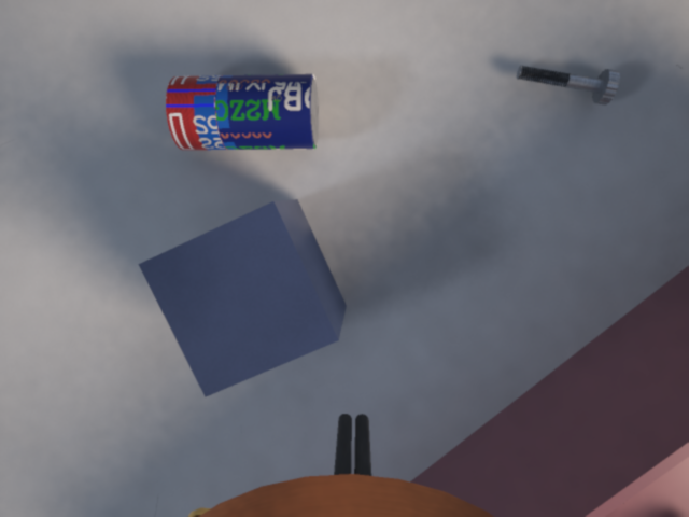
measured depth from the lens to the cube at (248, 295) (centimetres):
15
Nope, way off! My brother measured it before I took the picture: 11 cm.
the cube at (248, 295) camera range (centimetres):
11
